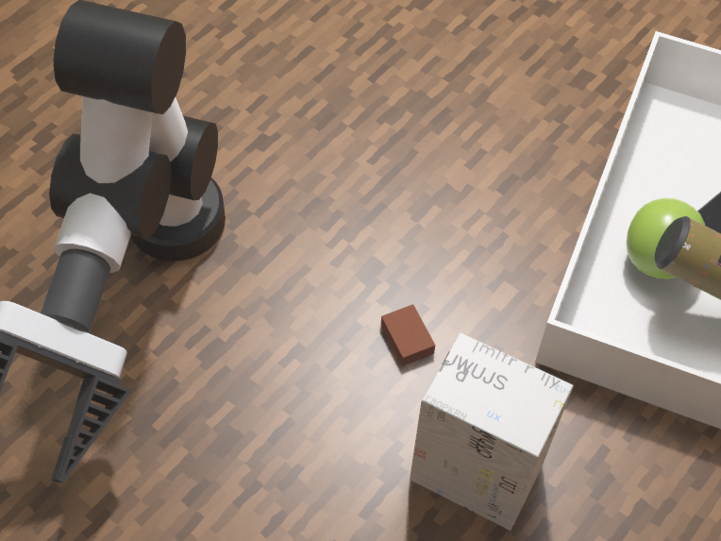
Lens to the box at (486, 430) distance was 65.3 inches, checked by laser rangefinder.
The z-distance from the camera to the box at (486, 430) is 65.3 inches.
